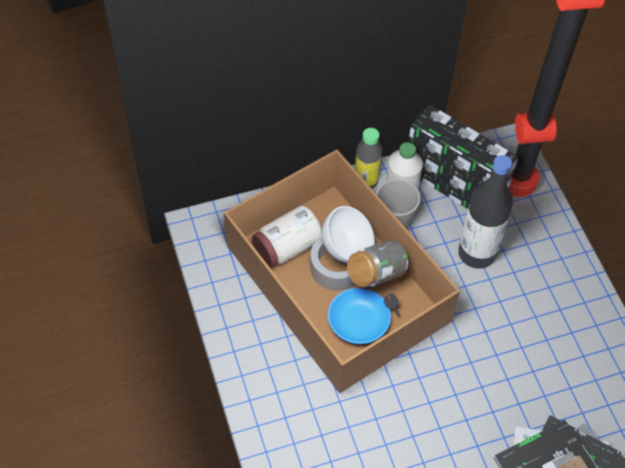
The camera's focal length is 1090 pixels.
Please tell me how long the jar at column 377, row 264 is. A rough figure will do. 0.1 m.
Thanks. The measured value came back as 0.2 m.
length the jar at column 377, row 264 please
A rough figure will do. 0.2 m.
